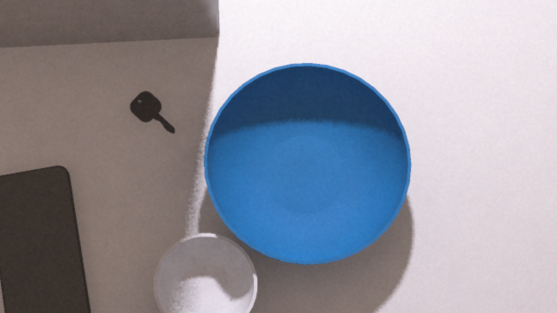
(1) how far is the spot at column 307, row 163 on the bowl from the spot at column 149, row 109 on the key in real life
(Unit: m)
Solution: 0.16 meters
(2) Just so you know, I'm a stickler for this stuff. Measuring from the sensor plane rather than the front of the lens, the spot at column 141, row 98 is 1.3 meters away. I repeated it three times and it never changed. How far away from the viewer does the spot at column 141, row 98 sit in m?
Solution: 1.3 meters
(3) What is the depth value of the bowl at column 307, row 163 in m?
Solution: 1.29 meters
